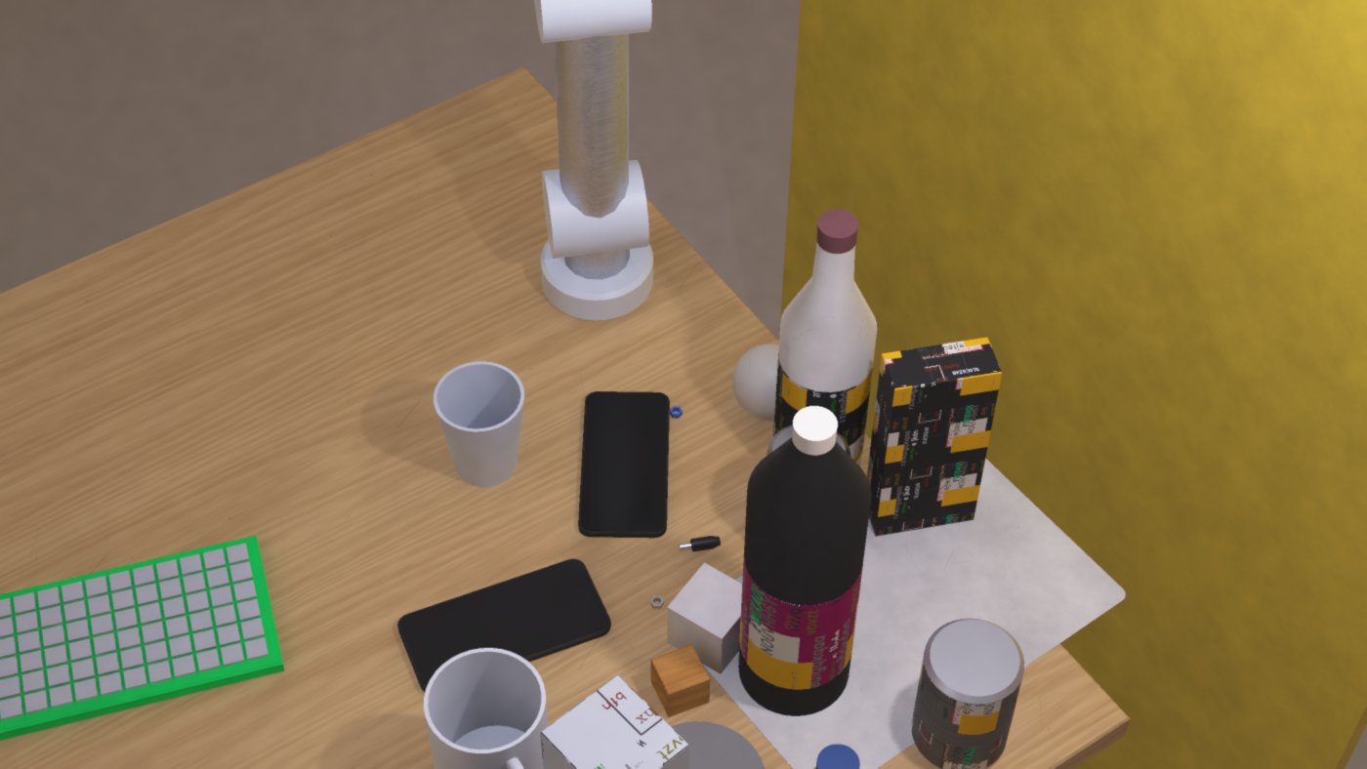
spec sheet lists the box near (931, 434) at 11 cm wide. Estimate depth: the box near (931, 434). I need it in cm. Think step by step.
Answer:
True size ~ 11.0 cm, as given
Edges: (872, 429), (987, 443)
Size in pixels = sqrt((987 - 872)**2 + (443 - 429)**2) = 116 px
Focal length ~ 2070 px
Depth = focal length * true size / size in pixels = 2070 * 11.0 / 116 = 196.3 cm
